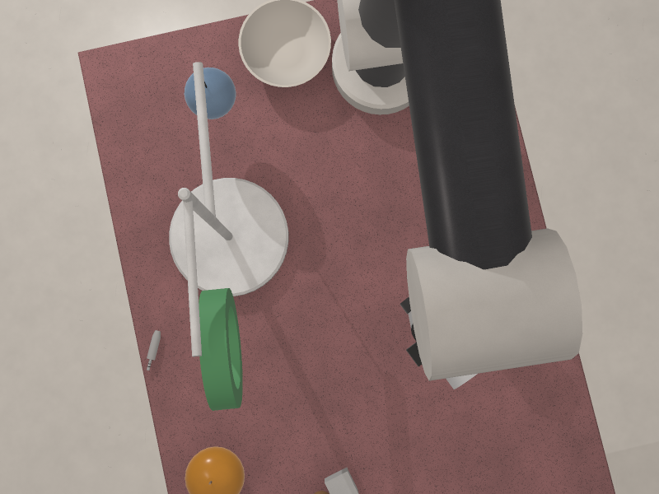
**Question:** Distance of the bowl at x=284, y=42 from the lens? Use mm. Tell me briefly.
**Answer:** Maybe 1045 millimeters.

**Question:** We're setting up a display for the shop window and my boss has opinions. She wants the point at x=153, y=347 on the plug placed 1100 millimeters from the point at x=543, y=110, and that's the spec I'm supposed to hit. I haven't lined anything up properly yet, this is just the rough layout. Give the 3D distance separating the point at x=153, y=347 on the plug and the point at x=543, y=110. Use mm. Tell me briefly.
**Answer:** Estimated: 1071 millimeters.

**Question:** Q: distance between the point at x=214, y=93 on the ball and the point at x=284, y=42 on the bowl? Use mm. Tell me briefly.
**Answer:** Around 159 millimeters.

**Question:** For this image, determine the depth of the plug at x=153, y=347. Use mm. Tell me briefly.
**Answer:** Maybe 999 millimeters.

